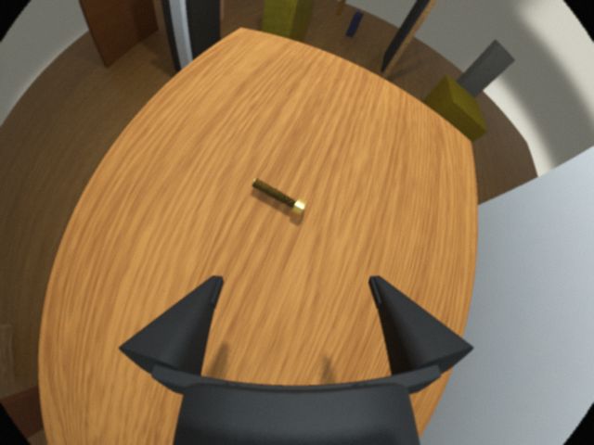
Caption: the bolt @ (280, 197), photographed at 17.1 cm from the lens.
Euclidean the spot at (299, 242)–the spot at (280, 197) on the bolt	4 cm.
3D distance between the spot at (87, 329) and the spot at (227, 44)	39 cm.
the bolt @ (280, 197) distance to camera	17.1 cm.
